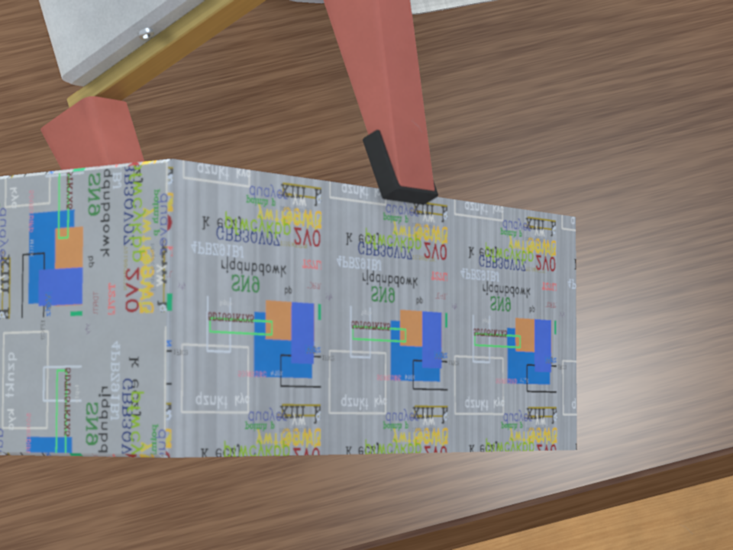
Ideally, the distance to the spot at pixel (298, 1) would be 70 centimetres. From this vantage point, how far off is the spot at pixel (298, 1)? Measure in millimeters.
1005
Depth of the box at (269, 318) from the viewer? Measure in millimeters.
561
